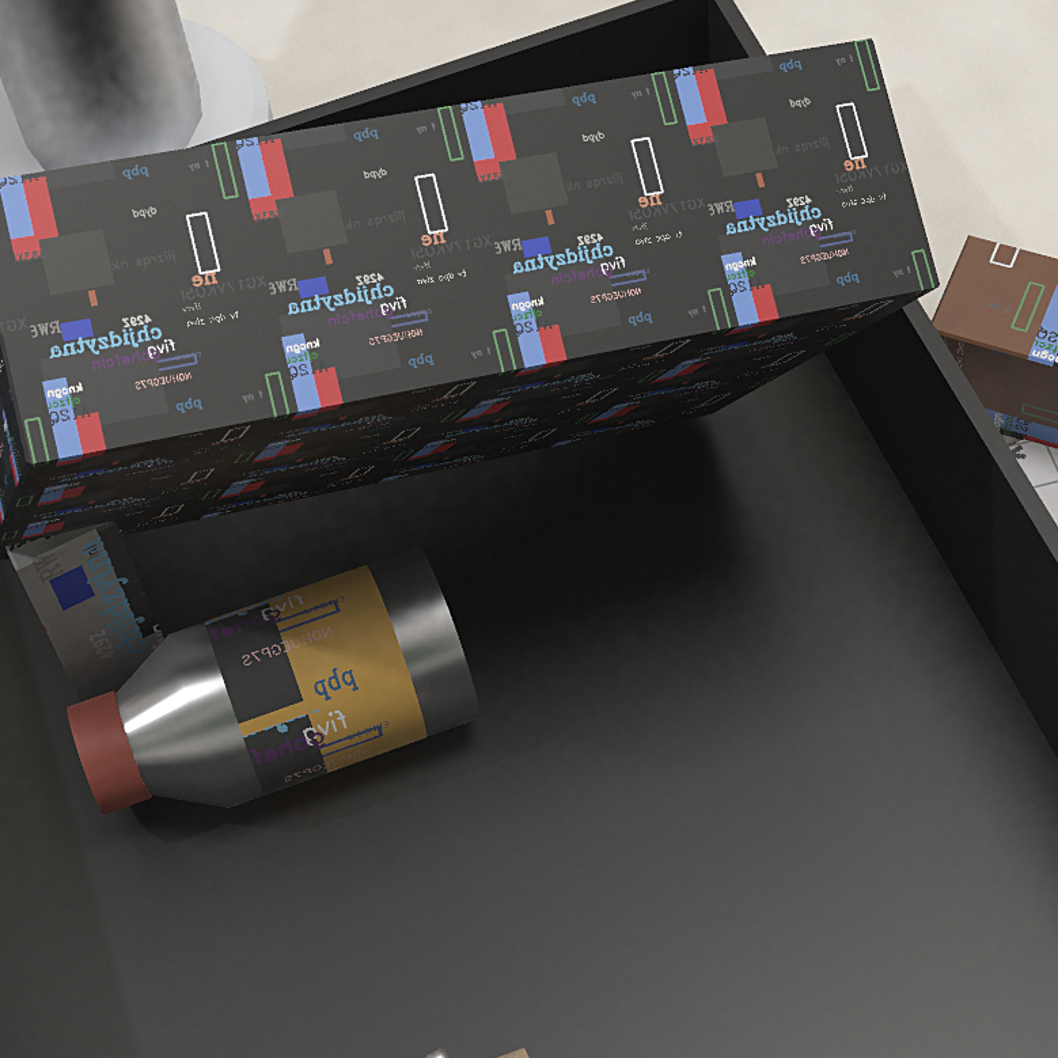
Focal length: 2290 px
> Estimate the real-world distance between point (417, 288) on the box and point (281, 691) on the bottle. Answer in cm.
~13.5 cm
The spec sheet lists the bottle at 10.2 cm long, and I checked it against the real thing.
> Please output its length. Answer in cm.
10.2 cm
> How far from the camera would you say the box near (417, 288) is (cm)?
~49.8 cm
